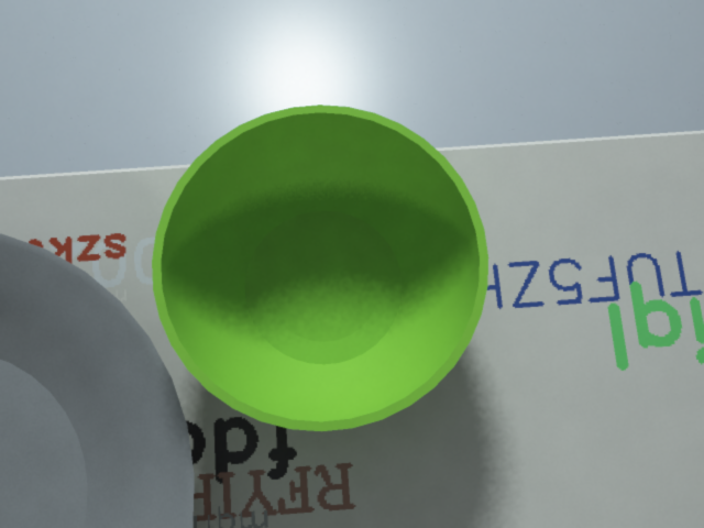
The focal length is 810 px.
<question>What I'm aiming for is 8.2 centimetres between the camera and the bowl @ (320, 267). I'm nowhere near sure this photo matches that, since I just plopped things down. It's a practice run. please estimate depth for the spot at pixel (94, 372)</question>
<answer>Around 28.8 centimetres.</answer>
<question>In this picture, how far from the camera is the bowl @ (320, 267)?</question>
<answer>Around 30.7 centimetres.</answer>
